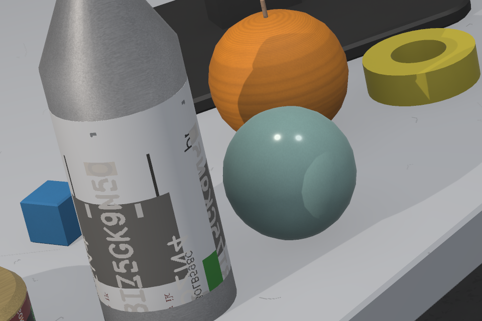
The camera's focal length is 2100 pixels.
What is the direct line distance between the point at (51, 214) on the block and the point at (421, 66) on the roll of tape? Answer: 22.8 centimetres
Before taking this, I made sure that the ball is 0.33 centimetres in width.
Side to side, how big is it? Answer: About 6.6 centimetres, going by the photo. Is 0.33 centimetres a typo?
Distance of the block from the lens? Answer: 109.5 centimetres
